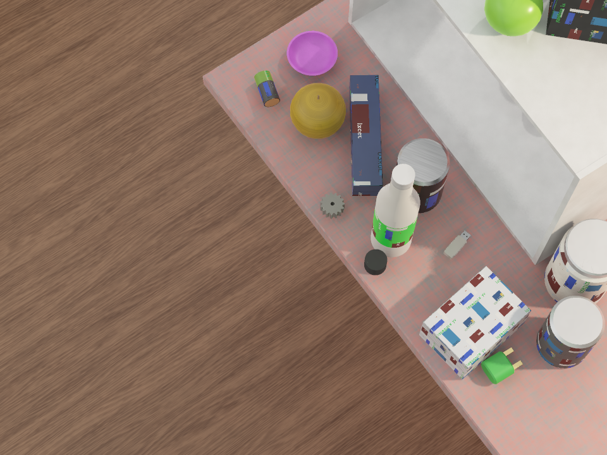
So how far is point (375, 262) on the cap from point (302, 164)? Around 0.6 feet.
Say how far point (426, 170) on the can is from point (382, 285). That's roughly 0.6 feet.
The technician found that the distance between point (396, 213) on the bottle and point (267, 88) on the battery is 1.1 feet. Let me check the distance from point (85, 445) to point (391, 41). It comes to 3.6 feet.
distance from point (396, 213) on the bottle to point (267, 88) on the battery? No need to estimate: it's 1.1 feet.
